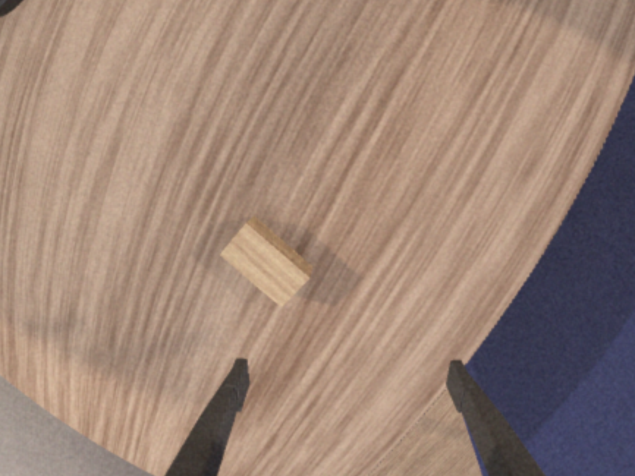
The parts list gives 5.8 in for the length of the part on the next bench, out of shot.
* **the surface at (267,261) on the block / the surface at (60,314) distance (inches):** 8.2
